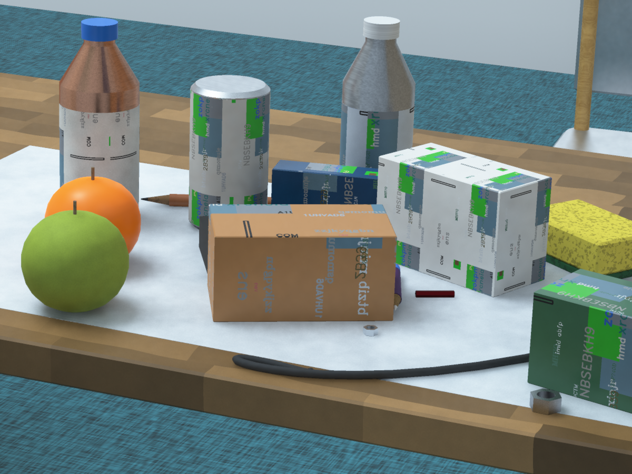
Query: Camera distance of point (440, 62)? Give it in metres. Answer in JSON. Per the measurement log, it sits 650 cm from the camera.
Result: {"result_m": 6.5}
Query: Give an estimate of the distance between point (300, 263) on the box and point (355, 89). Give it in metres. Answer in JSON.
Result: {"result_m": 0.25}
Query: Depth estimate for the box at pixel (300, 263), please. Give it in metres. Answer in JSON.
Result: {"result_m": 1.57}
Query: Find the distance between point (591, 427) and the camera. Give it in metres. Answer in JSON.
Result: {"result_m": 1.42}
